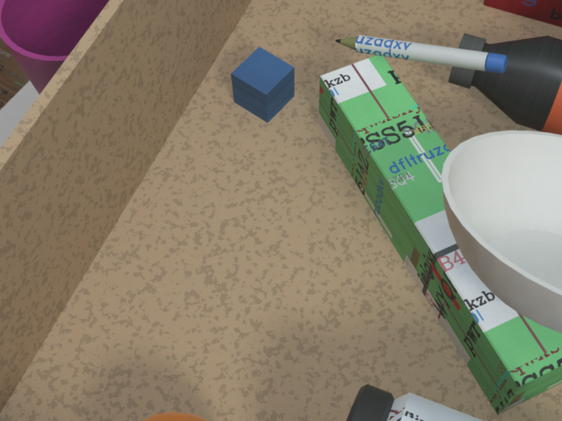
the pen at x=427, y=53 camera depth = 42.3 cm.
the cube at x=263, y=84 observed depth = 45.5 cm.
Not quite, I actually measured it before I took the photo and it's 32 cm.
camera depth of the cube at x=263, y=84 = 32 cm.
